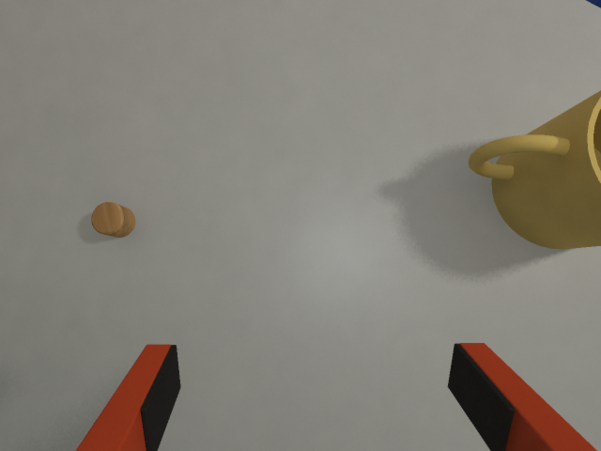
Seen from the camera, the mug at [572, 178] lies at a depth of 0.197 meters.
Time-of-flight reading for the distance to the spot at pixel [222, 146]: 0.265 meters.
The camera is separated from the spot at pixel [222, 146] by 0.265 meters.
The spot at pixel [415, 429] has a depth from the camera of 0.24 meters.
